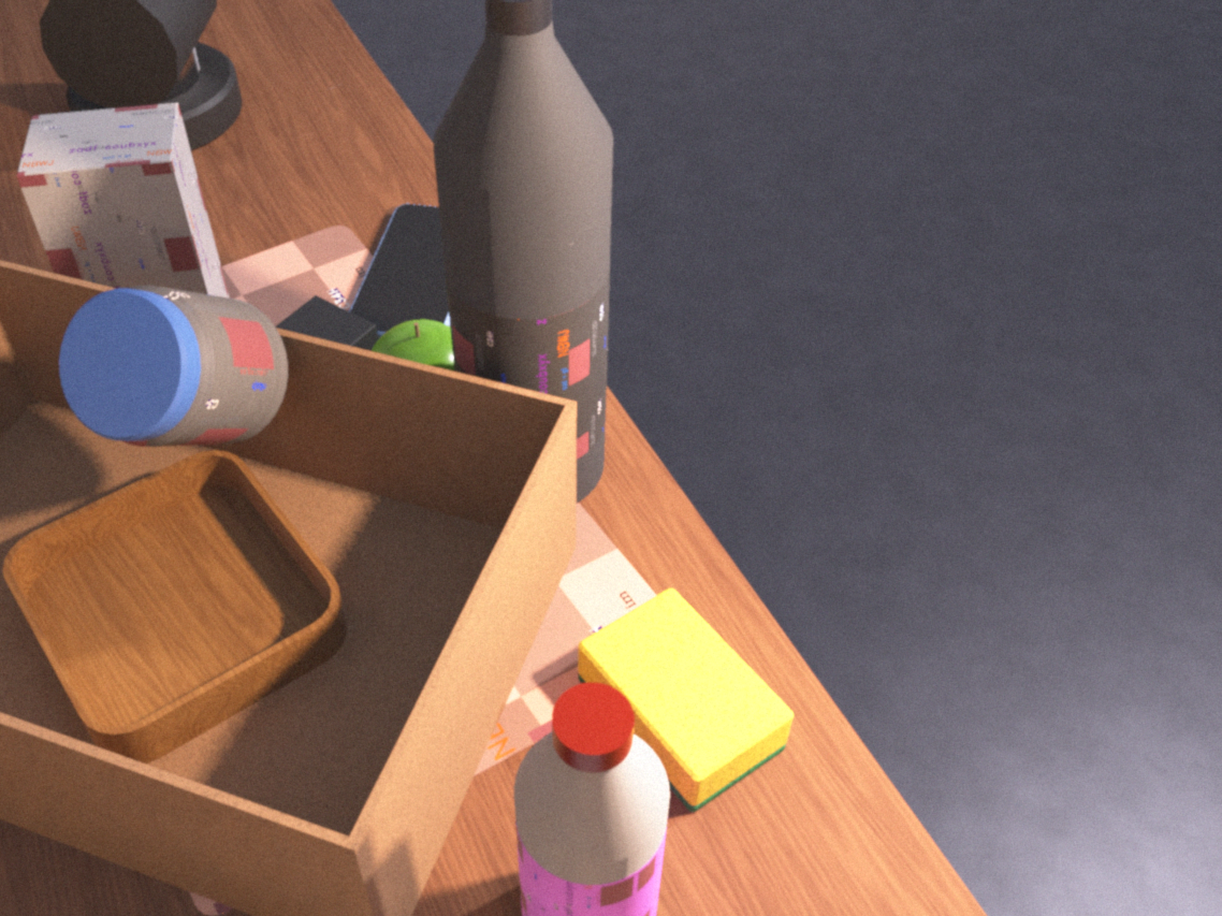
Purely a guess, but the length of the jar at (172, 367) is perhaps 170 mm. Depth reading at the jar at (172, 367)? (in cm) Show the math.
Real size ≈ 11.4 cm
Edges: (59, 366), (287, 366)
Size in the image = 287 - 59 = 228 px
Focal length ≈ 1250 px
Depth = focal length · real size / size in the image = 1250 · 11.4 / 228 = 62.5 cm
